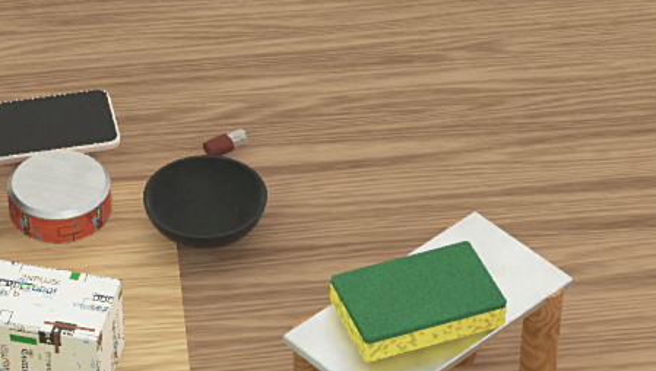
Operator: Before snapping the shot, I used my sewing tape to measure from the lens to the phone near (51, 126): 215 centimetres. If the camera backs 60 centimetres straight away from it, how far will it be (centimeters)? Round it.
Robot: 275 centimetres
